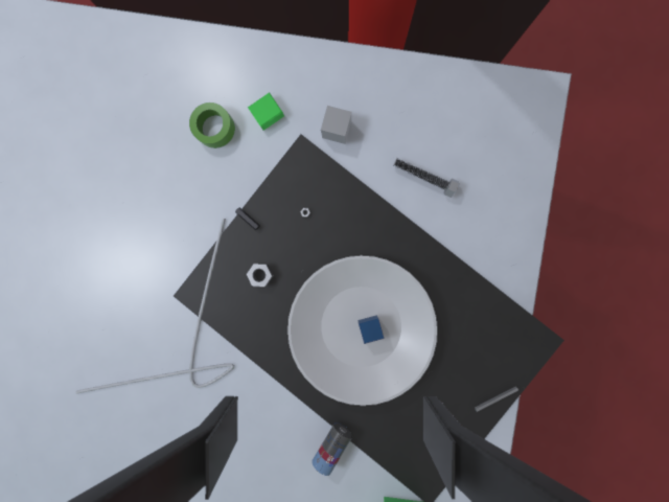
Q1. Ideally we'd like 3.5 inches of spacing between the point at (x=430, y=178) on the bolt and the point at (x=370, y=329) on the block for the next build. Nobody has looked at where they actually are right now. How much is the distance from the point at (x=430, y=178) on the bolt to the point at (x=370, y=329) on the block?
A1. 7.4 inches

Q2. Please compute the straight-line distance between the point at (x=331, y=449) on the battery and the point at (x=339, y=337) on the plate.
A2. 4.9 inches

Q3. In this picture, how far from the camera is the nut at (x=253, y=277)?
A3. 16.6 inches

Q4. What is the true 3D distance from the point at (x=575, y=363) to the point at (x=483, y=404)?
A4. 43.3 inches

